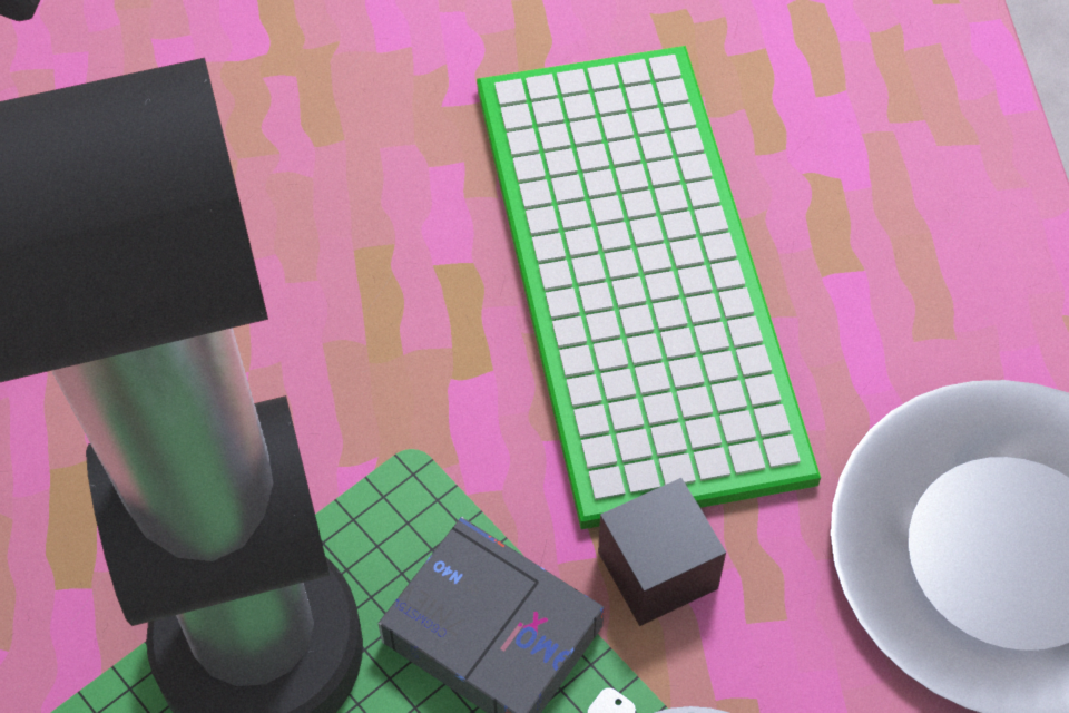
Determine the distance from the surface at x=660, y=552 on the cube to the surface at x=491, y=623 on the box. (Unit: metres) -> 0.091 m
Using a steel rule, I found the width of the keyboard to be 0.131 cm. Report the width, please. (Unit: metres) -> That 0.131 cm doesn't fit this picture. I'd estimate 0.131 m.
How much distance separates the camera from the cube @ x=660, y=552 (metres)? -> 0.911 m
